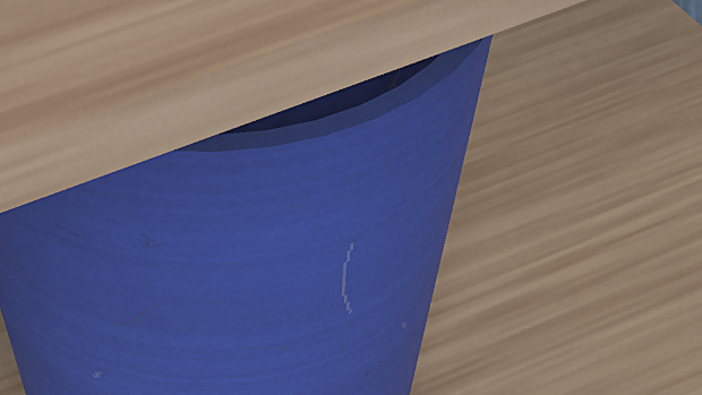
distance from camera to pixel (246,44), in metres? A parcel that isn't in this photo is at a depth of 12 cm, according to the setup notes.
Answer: 0.246m
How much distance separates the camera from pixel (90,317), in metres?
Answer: 0.348m
